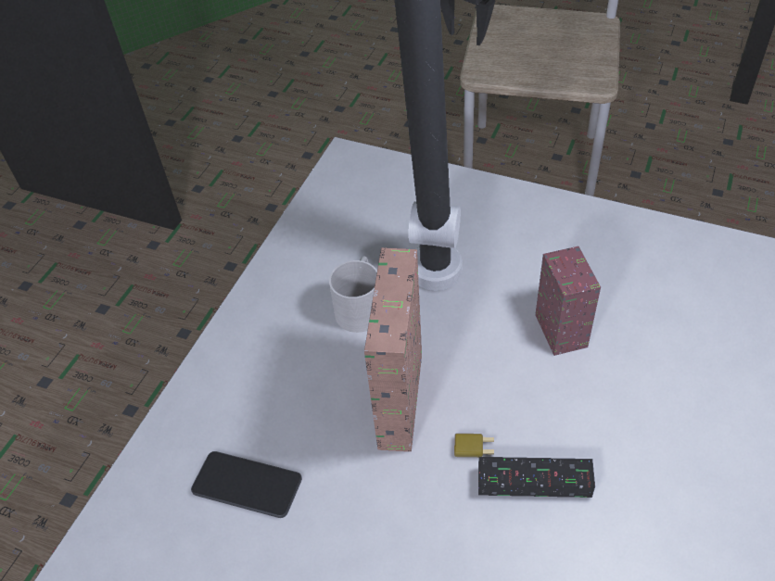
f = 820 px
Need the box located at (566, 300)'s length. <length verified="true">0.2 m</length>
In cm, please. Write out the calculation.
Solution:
Actual size ≈ 20.0 cm (from the question)
There's nothing to calculate: the length is 20.0 cm.
